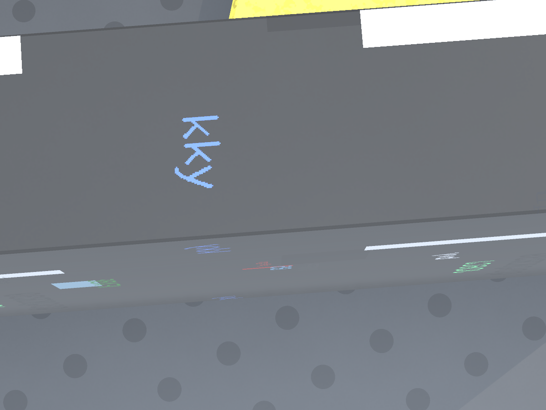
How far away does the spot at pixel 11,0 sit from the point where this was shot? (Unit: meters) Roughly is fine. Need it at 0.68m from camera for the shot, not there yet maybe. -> 0.55m.
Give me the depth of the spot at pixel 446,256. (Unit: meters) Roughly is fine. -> 0.43m.
